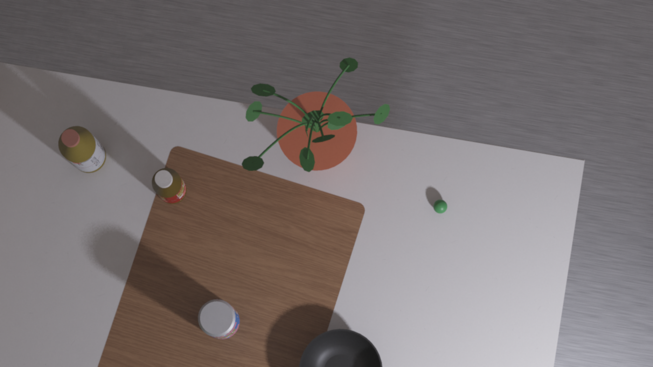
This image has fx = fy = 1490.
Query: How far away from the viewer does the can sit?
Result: Around 2.63 m
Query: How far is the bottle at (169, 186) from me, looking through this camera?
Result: Around 2.64 m
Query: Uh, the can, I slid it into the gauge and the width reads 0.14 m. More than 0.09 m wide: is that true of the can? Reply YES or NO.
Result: YES
